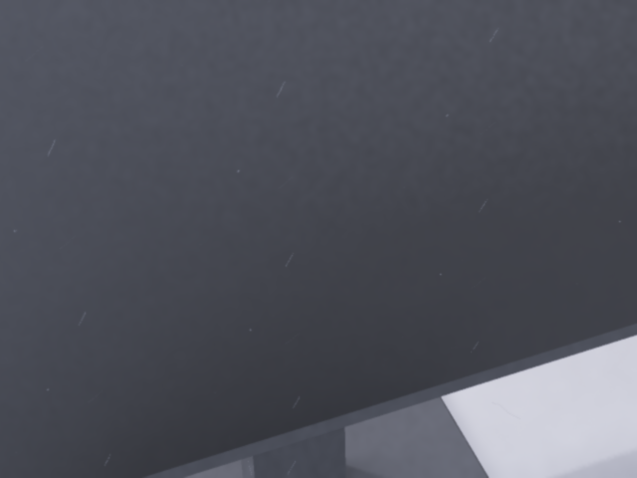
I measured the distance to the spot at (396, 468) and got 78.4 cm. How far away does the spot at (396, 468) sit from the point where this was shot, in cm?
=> 78.4 cm.
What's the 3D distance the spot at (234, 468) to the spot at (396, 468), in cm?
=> 8 cm.
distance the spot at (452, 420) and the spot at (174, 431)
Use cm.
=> 17.7 cm.
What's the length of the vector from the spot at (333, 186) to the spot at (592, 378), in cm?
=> 26.7 cm.
